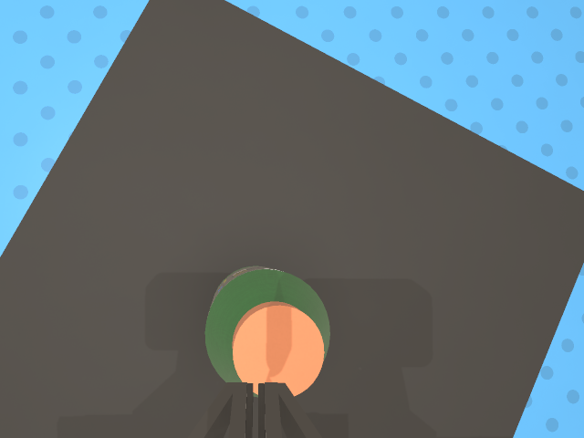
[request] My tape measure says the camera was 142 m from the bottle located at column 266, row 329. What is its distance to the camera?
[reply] I think there's been a mix-up: it looks like 142 millimetres, not 142 m.
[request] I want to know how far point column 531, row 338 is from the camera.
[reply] roughly 282 millimetres
